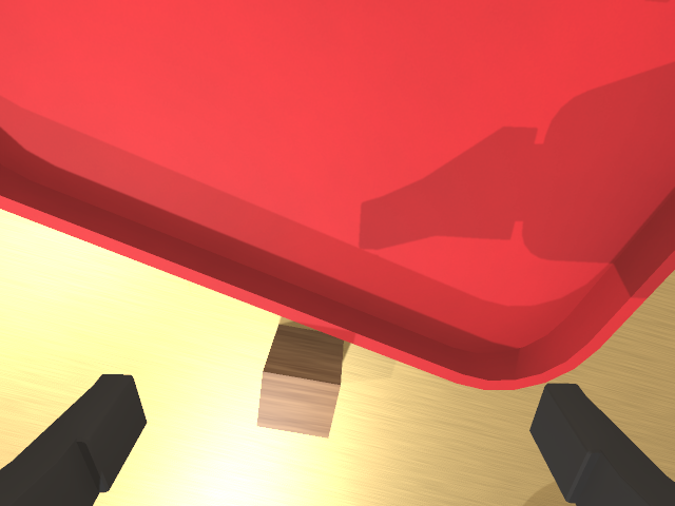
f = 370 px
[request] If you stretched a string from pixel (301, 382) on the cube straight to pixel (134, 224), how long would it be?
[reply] approximately 9.8 cm
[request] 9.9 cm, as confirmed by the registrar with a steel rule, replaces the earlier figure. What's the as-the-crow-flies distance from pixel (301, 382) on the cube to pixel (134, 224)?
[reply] 9.9 cm
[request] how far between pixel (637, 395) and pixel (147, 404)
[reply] approximately 26.6 cm
